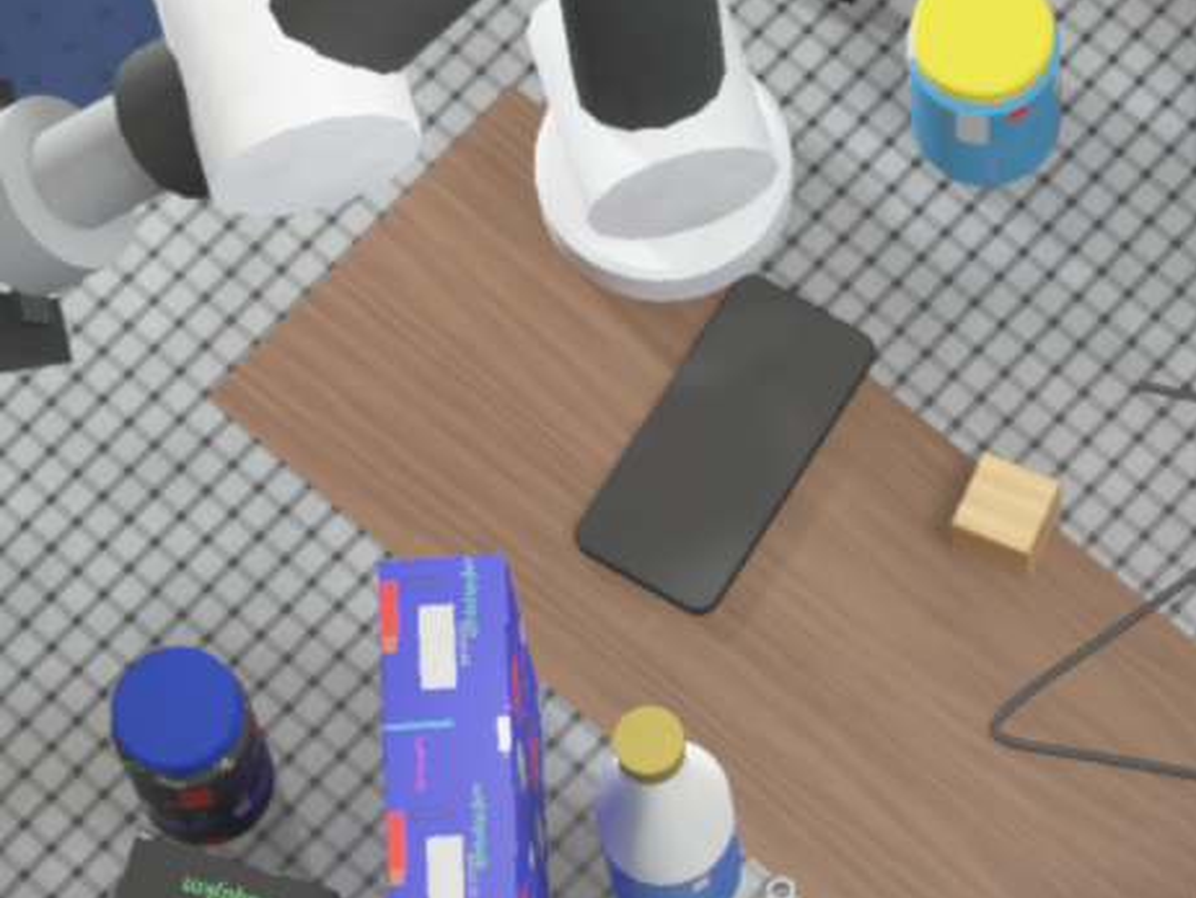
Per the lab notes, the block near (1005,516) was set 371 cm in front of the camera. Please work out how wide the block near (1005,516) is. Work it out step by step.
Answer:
Depth = 371.0 cm (as stated)
Edges: (965, 498), (1046, 532)
Apparent size = sqrt((1046 - 965)**2 + (532 - 498)**2) = 88 px
Focal length ~ 6480 px
Physical size = depth * apparent size / focal length = 371.0 * 88 / 6480 = 5.0 cm
